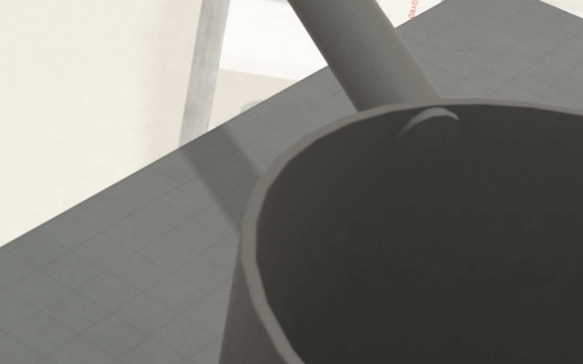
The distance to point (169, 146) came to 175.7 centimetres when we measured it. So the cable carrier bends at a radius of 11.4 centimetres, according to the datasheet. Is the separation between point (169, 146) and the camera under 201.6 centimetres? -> yes
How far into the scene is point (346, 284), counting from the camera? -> 29.5 centimetres
